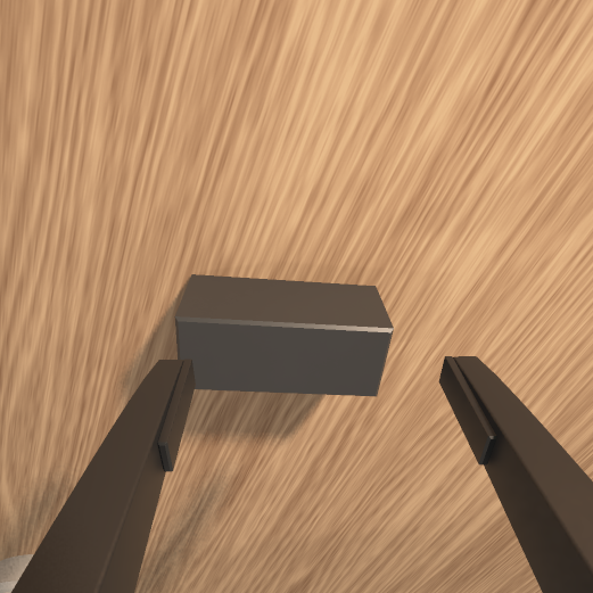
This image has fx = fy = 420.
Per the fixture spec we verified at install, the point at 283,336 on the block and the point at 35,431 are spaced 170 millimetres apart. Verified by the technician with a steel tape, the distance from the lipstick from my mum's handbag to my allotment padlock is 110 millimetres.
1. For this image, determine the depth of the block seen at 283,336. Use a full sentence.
The depth of the block seen at 283,336 is 164 millimetres.
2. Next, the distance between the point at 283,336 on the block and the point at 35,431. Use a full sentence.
The point at 283,336 on the block and the point at 35,431 are 170 millimetres apart.
